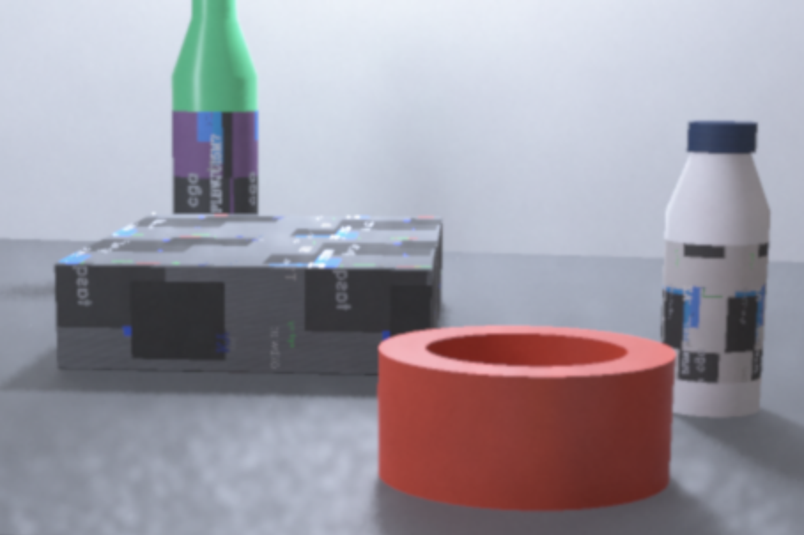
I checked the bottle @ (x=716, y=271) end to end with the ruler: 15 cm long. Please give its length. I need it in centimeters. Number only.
15
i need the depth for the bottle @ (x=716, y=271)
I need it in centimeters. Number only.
88
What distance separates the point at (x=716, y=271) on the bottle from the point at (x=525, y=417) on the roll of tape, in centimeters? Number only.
22
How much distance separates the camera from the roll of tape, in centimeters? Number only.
71
